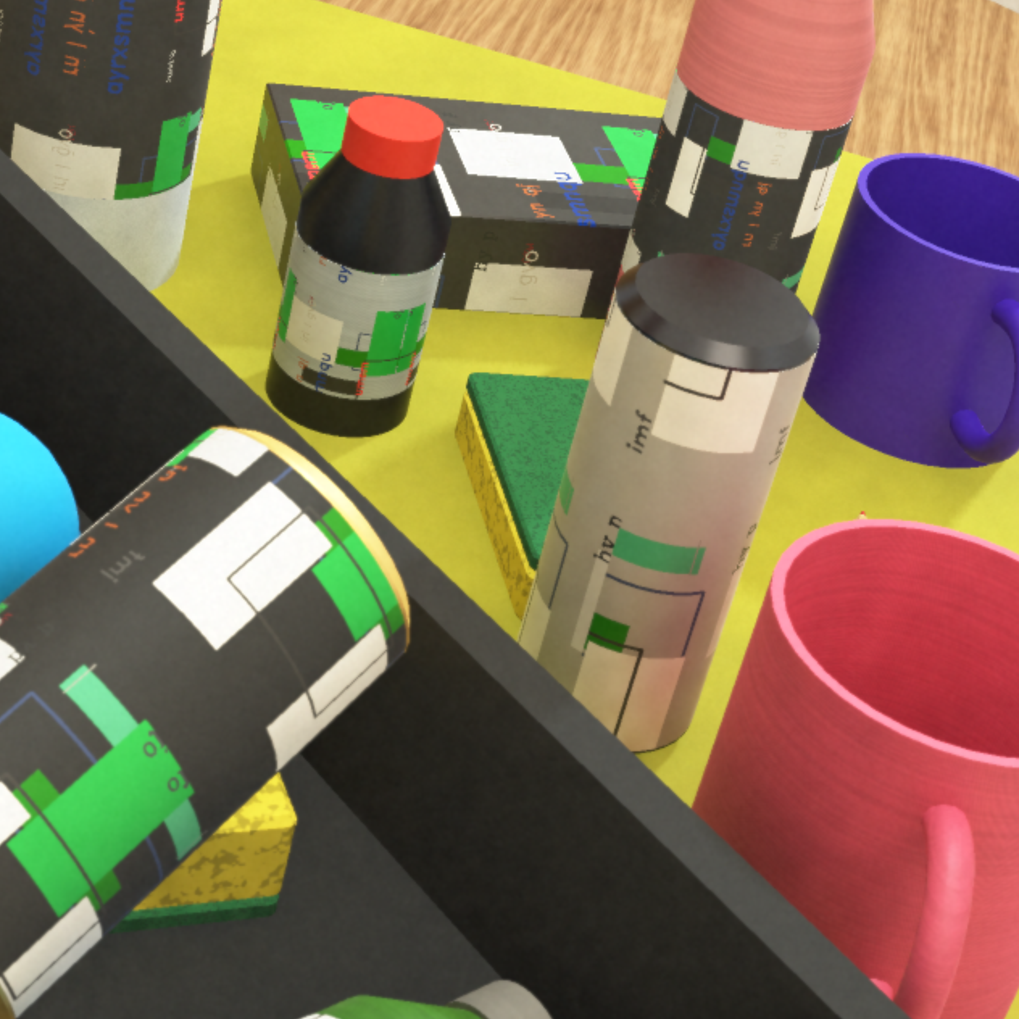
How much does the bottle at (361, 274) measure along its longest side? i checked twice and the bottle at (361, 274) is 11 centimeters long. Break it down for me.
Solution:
True span ≈ 11.0 cm (given)
No estimate is needed, so the answer is 11.0 cm.
